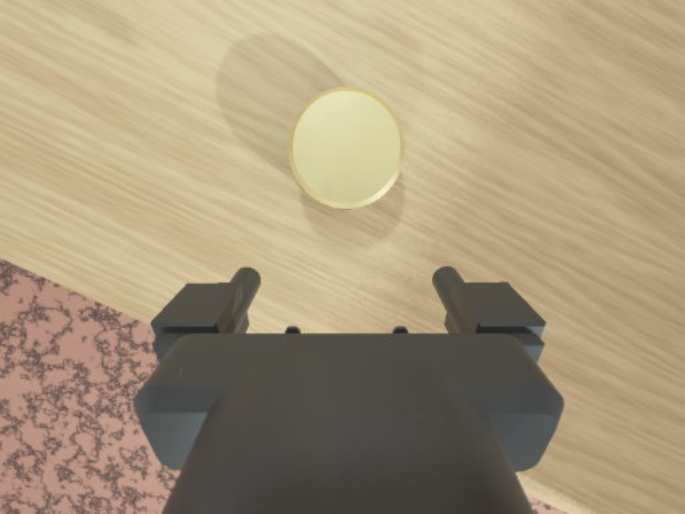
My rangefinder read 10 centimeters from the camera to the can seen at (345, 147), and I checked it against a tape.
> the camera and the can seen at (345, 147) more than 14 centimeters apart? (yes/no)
No
